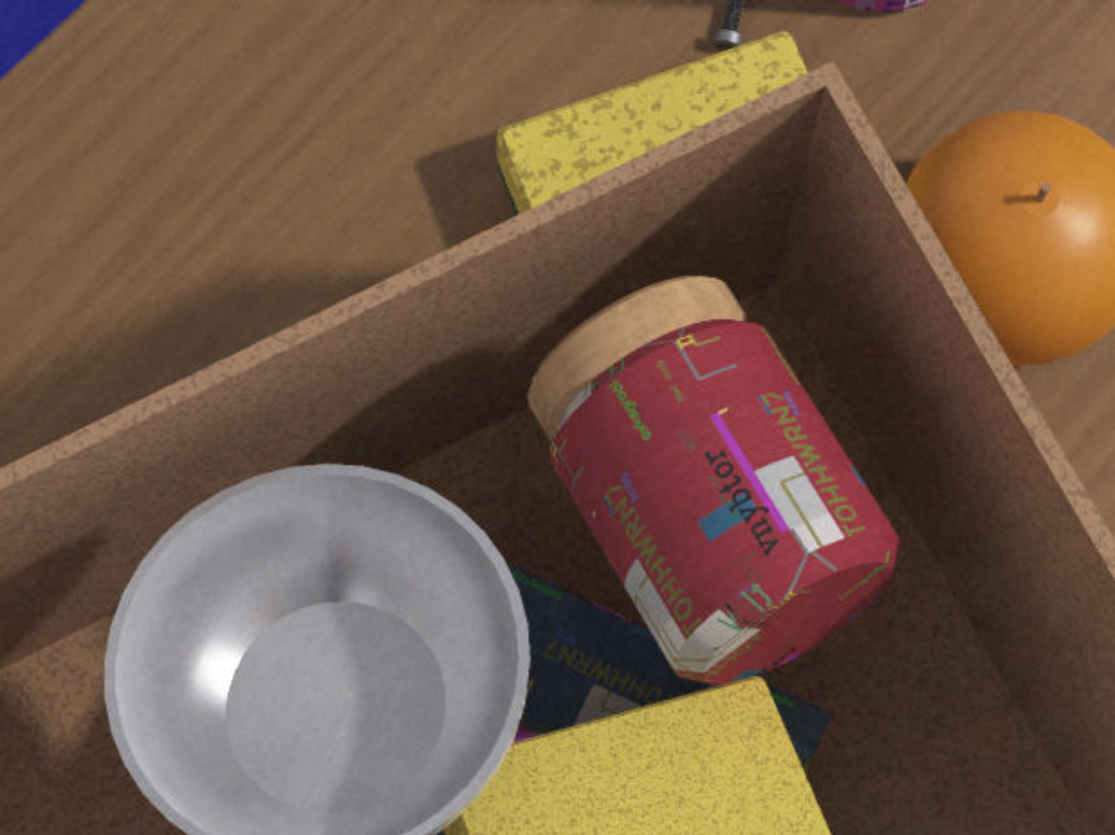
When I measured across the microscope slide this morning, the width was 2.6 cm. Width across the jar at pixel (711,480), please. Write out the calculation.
Distance from the camera ≈ 80.3 cm
Opposite edges: (599, 543), (817, 412)
Span in the image = √((817 − 599)² + (543 − 412)²) = 254 px
Focal length ≈ 2960 px
Physical span = distance from the camera × span in the image ÷ focal length = 80.3 × 254 ÷ 2960 = 6.9 cm
